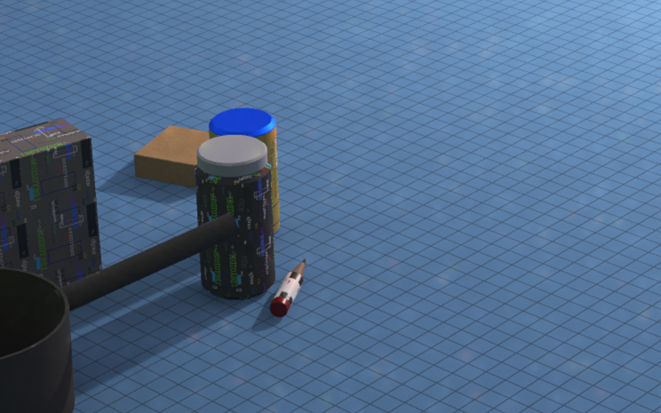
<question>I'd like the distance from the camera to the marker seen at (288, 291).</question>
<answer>The depth is 1.96 meters.</answer>
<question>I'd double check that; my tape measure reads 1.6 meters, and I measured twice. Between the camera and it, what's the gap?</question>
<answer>The stated value is 1.6 meters.</answer>
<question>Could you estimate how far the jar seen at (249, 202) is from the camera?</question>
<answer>1.58 meters from the camera.</answer>
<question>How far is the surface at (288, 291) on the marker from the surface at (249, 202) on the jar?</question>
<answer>Straight line: 0.08 meters.</answer>
